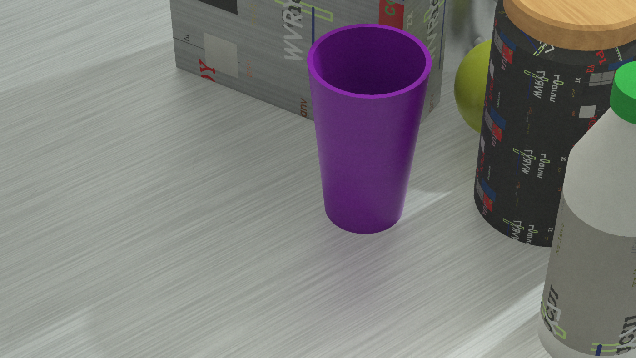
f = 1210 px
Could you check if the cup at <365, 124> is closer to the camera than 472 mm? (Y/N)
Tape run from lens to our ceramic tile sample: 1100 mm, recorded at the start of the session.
N
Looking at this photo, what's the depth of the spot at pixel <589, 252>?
About 563 mm
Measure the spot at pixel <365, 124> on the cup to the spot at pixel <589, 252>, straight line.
About 134 mm
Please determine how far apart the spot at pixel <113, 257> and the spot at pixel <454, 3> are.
About 269 mm
